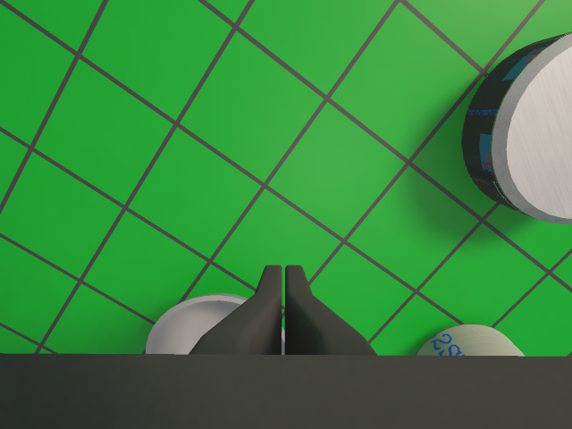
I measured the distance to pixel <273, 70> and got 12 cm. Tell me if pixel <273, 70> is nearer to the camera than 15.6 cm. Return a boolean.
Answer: true
